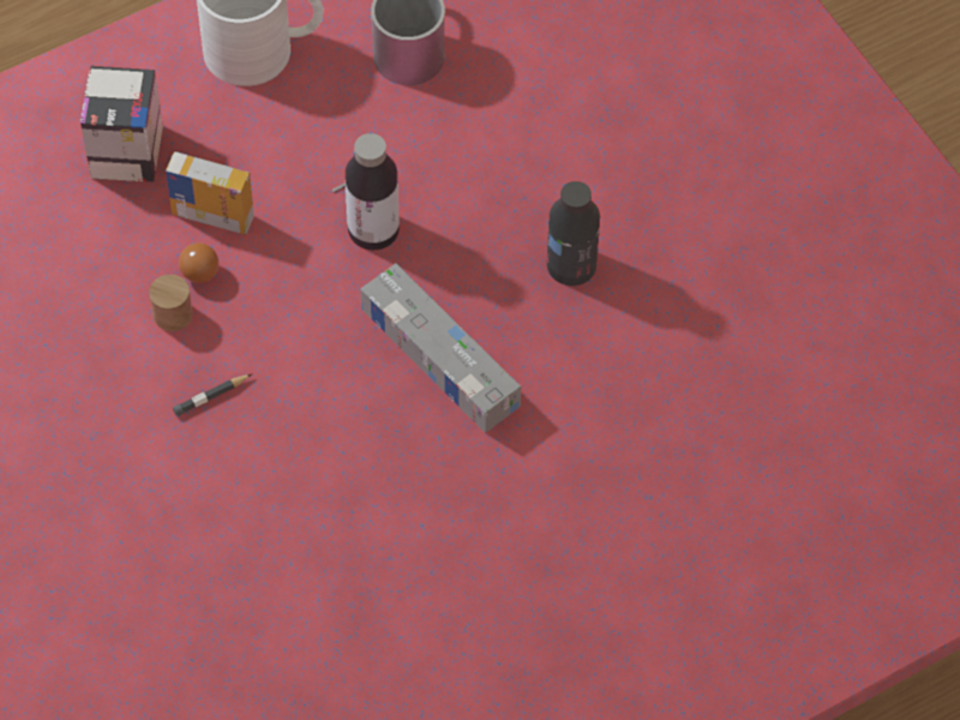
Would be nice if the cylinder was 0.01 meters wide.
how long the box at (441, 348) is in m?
roughly 0.19 meters

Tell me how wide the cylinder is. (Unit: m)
roughly 0.04 meters

